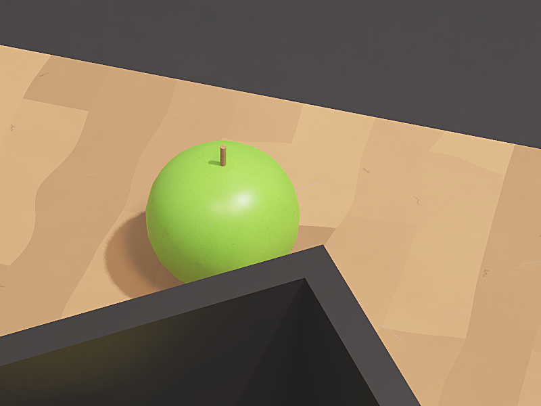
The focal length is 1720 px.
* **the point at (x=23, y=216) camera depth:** 78.7 centimetres
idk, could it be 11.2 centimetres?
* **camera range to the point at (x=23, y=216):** 78.7 centimetres
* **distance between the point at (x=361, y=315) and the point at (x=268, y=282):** 3.5 centimetres
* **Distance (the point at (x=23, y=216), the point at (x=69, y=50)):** 107.7 centimetres
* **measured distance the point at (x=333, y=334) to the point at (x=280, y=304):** 2.7 centimetres
